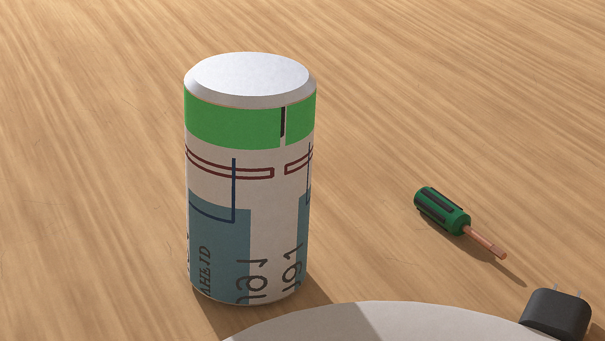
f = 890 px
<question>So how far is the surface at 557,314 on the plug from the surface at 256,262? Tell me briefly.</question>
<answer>Estimated: 6.1 inches.</answer>
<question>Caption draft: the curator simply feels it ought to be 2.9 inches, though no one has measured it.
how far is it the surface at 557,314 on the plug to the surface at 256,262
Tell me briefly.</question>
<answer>Roughly 6.1 inches.</answer>
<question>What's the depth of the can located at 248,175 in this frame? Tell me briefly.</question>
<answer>Maybe 17.1 inches.</answer>
